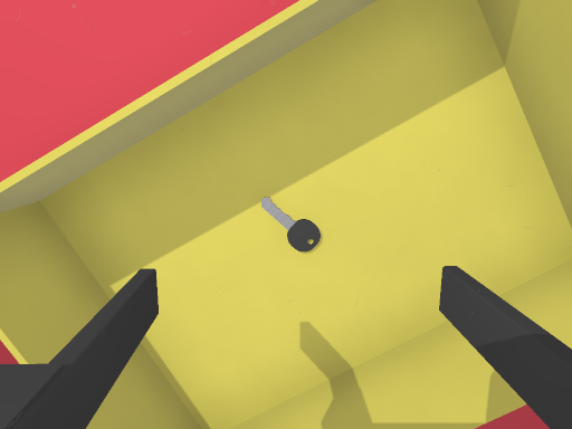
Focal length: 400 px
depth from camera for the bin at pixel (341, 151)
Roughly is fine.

25 cm

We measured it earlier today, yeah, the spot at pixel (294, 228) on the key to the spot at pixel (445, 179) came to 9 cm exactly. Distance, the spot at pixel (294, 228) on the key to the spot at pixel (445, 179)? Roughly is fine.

9 cm

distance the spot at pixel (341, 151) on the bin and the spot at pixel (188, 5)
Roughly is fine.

11 cm

